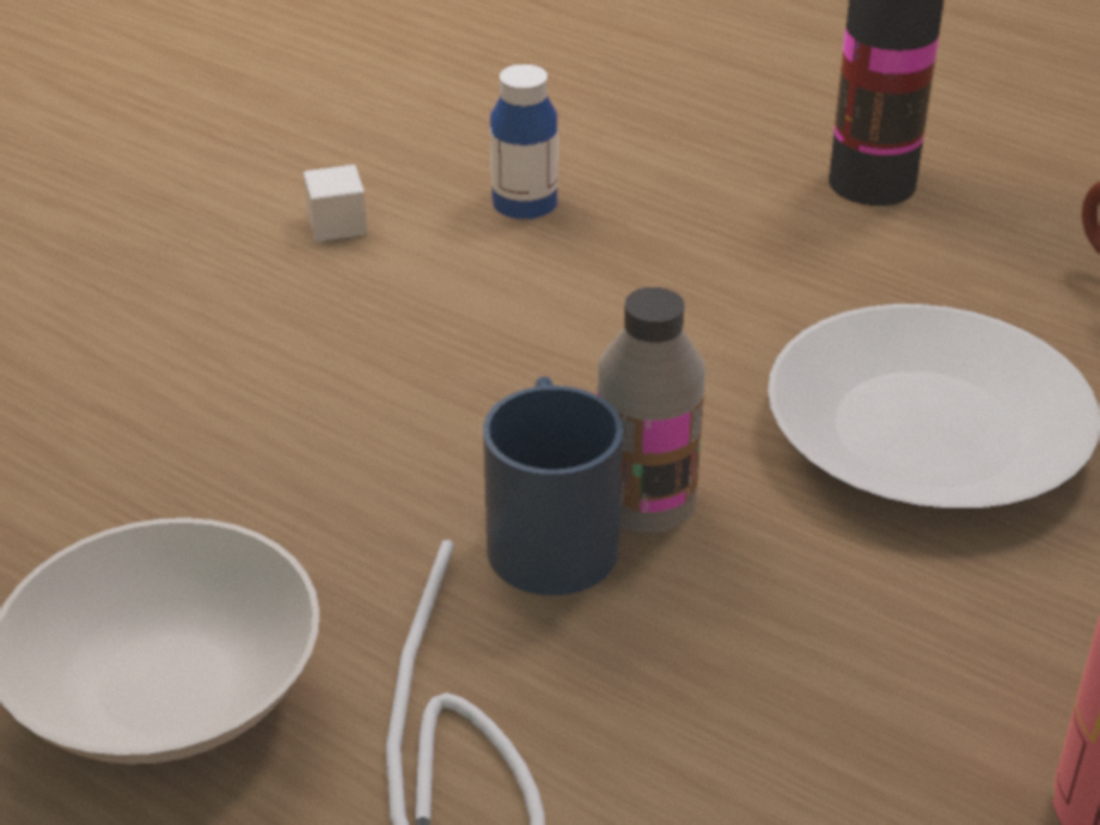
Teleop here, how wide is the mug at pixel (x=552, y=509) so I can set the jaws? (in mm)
66 millimeters
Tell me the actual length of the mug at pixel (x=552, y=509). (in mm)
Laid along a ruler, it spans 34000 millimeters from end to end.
About 108 millimeters, going by the photo. Is 34000 millimeters a typo?
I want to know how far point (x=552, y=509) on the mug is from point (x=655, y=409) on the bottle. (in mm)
74 millimeters
